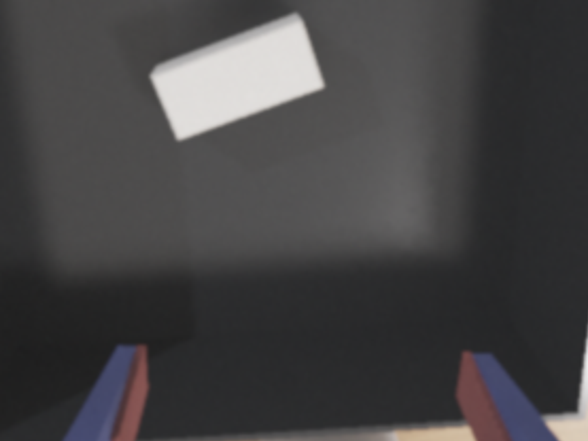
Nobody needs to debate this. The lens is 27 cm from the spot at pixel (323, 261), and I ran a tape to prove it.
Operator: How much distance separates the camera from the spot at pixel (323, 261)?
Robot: 27 cm
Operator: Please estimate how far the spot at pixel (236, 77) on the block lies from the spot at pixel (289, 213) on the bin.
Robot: 6 cm
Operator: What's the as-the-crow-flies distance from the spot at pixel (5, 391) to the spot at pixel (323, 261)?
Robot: 13 cm
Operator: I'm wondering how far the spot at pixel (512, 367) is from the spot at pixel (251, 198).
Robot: 12 cm
